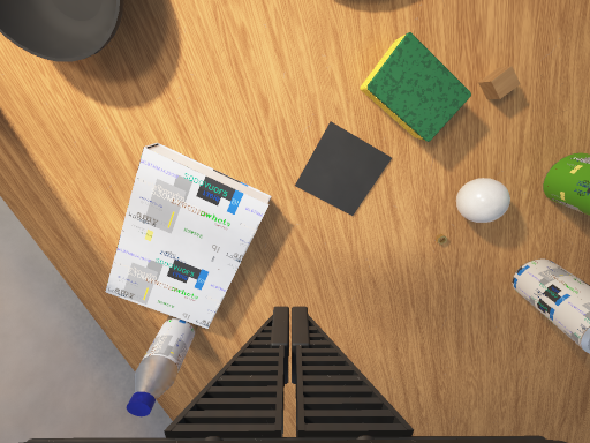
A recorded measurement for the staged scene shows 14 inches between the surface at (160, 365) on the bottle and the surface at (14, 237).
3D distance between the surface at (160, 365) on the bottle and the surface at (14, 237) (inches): 14
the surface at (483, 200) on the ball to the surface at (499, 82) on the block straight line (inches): 5.8
